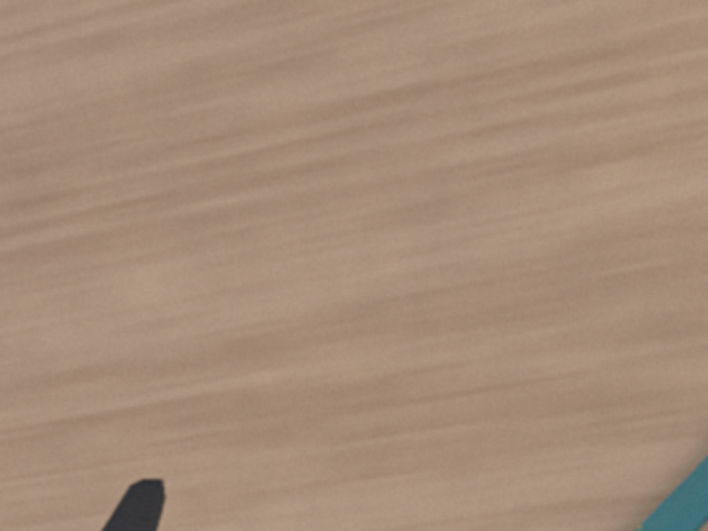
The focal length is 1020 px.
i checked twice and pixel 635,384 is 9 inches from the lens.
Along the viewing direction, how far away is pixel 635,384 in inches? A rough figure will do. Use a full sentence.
Seen from the camera, pixel 635,384 lies at a depth of 9 inches.
